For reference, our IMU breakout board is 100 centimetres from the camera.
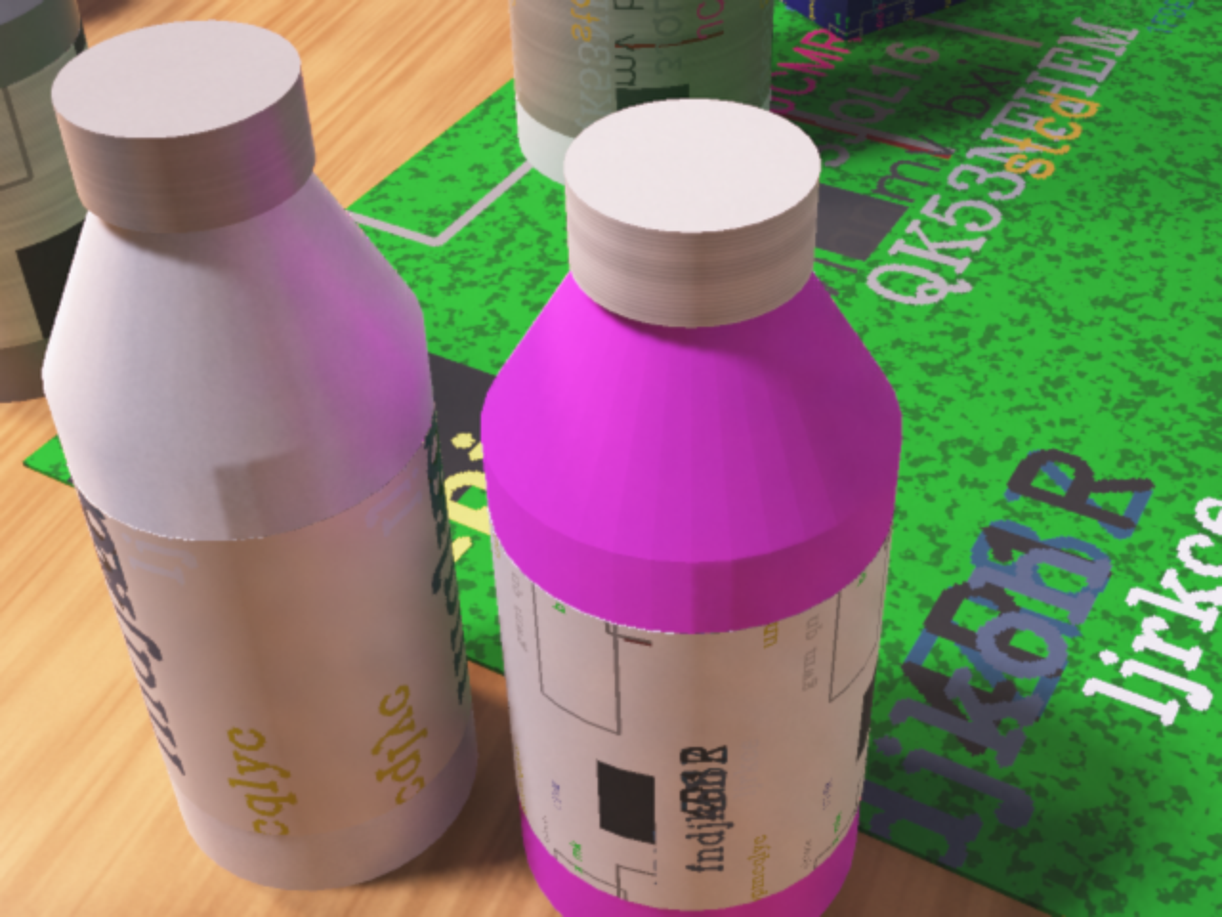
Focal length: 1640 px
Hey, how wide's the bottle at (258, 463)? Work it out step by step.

Distance from the camera ≈ 22.6 cm
Endpoints: (83, 507), (433, 398)
Apparent size = √((433 − 83)² + (507 − 398)²) = 367 px
Real size = distance from the camera × apparent size ÷ focal length = 22.6 × 367 ÷ 1640 = 5.1 cm
